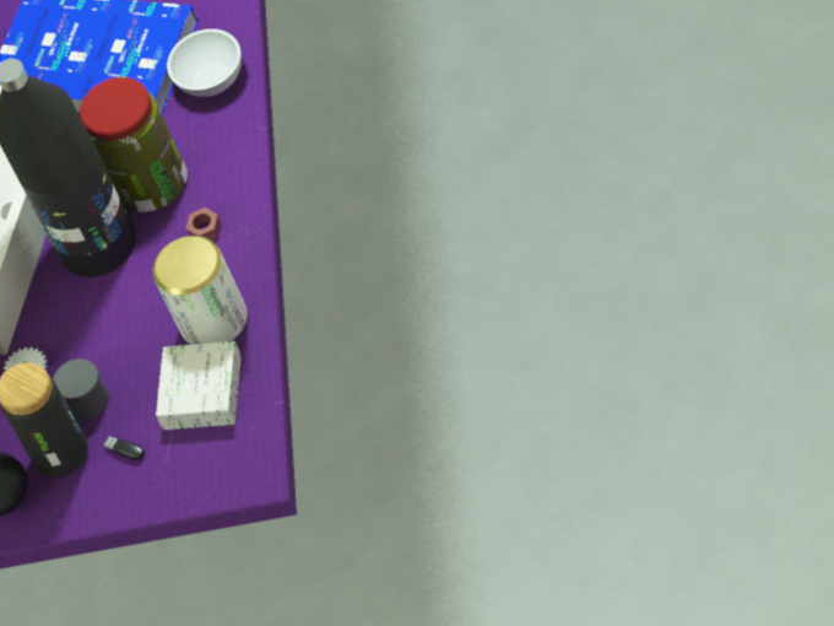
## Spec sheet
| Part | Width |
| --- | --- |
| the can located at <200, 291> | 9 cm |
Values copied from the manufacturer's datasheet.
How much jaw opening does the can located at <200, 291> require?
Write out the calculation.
Real size = 9.0 cm (from the question)
So the width is 9.0 cm.
